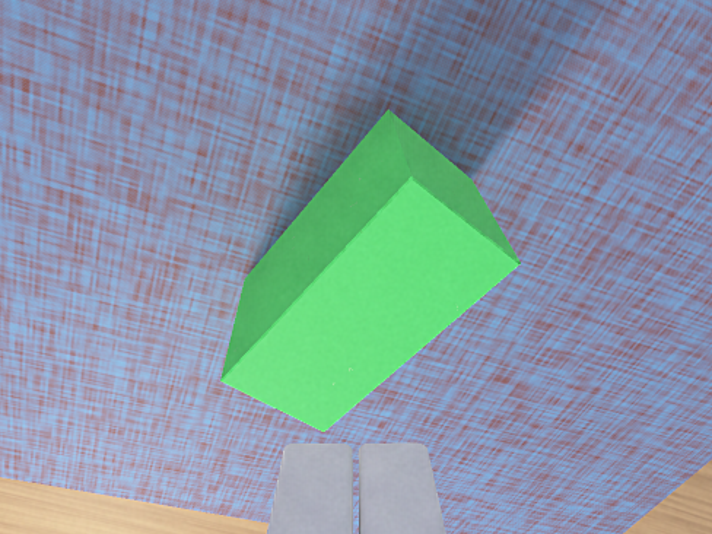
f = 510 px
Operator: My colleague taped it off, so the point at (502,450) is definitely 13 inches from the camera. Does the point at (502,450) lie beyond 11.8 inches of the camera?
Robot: Yes.
